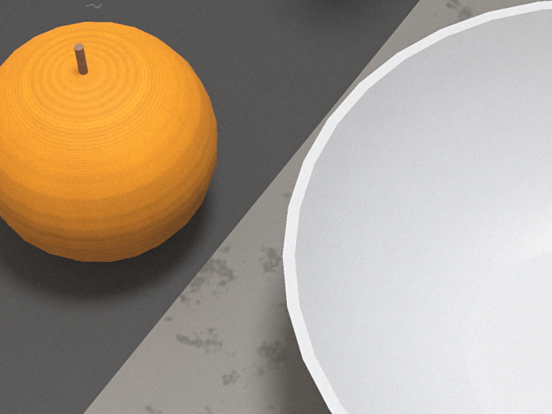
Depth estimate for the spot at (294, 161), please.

Approximately 471 millimeters.

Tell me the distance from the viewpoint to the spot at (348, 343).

Approximately 401 millimeters.

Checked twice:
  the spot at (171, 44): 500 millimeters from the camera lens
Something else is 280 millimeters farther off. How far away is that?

780 millimeters.

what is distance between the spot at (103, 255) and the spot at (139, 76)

Approximately 51 millimeters.

